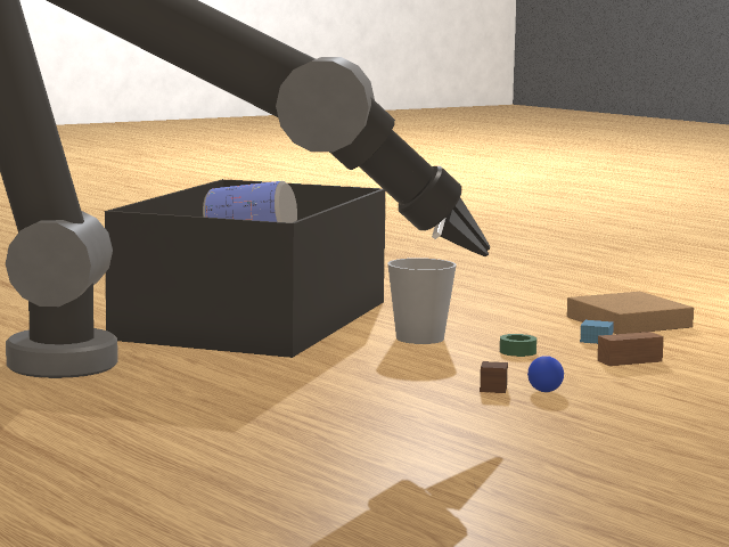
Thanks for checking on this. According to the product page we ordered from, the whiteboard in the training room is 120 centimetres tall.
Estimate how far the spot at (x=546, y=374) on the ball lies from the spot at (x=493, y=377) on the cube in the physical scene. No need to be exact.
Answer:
6 centimetres
